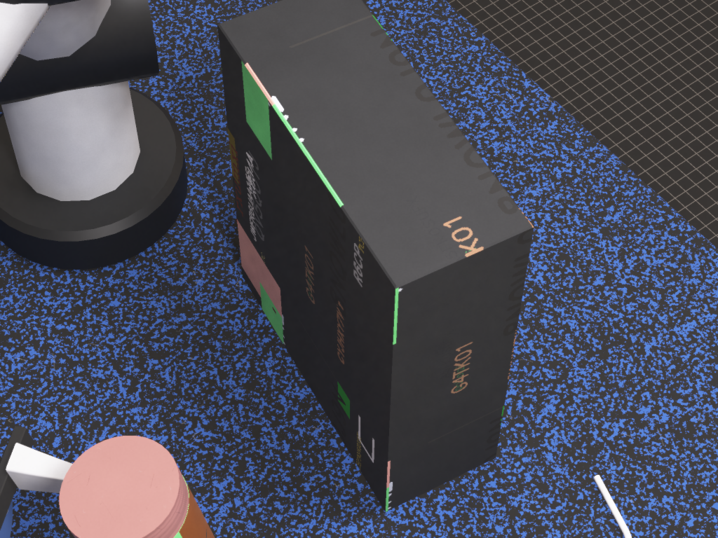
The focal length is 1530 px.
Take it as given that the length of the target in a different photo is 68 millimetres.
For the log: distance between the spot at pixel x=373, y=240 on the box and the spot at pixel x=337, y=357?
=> 128 millimetres
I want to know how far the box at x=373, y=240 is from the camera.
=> 629 millimetres
